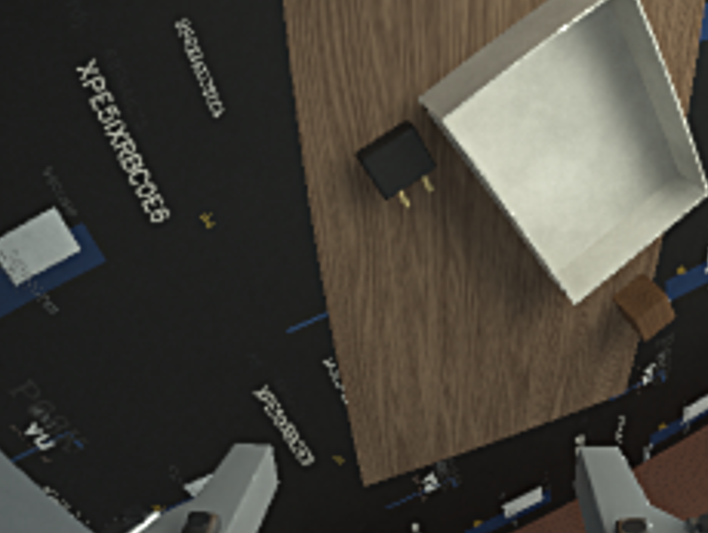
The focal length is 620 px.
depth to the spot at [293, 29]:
34.2 centimeters
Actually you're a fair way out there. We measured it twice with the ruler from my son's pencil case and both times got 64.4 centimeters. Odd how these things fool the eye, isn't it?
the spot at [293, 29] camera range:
64.4 centimeters
